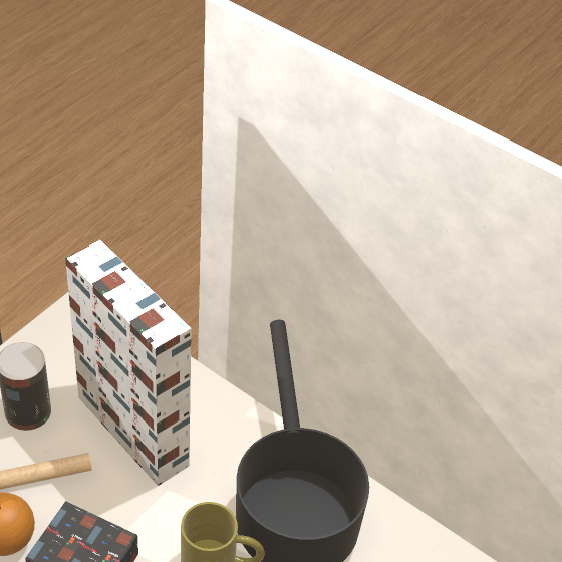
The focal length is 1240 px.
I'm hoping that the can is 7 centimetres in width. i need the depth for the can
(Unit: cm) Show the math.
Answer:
Actual size ~ 6.4 cm
Edge pixels: (0, 389), (47, 383)
Size in the image = sqrt((47 - 0)**2 + (389 - 383)**2) = 47 px
Depth = focal length * actual size / size in the image = 1240 * 6.4 / 47 = 168.9 cm
